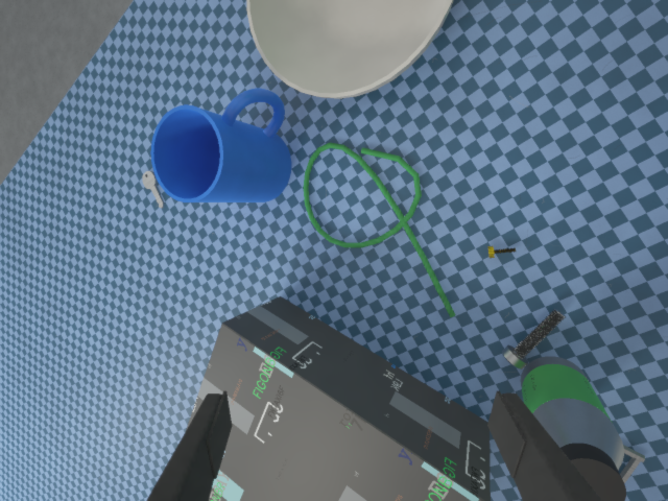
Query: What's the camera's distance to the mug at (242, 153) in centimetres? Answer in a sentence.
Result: In camera coordinates, the mug at (242, 153) has a depth of 28.2 centimetres.
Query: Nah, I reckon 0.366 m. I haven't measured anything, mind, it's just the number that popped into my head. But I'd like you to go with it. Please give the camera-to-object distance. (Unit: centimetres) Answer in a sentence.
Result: The scene depth at the mug at (242, 153) is 28.2 centimetres.
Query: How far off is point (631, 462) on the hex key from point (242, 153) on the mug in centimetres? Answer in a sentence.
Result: The straight-line distance between point (242, 153) on the mug and point (631, 462) on the hex key is 37.8 centimetres.
